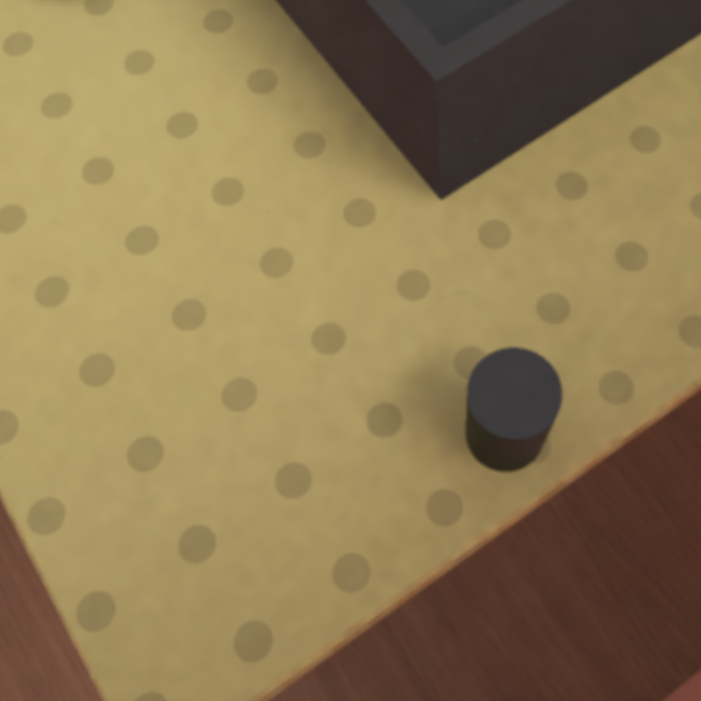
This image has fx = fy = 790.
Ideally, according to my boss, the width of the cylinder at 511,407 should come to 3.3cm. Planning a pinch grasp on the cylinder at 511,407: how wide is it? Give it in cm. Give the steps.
Depth ≈ 24.3 cm
Edge pixels: (467, 389), (550, 428)
Size in the image = √((550 - 467)² + (428 - 389)²) = 92 px
Actual size = depth × size in the image / focal length = 24.3 × 92 / 790 = 2.8 cm
